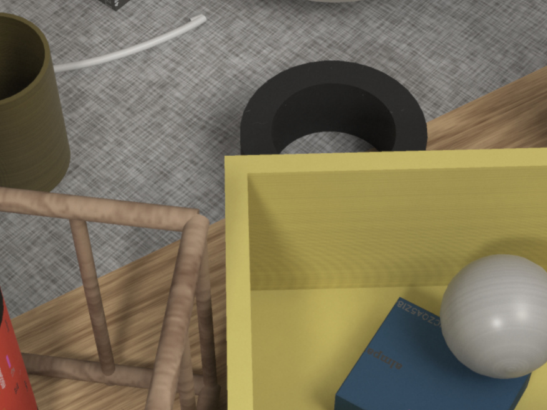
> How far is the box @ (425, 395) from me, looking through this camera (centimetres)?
73.4 cm
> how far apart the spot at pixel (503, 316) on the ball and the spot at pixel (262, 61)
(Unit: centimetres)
30 cm
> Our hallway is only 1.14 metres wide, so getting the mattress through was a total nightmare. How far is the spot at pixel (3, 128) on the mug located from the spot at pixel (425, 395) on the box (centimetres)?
28.8 cm
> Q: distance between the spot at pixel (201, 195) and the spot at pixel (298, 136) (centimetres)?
7.7 cm
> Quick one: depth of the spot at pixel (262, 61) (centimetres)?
91.8 cm
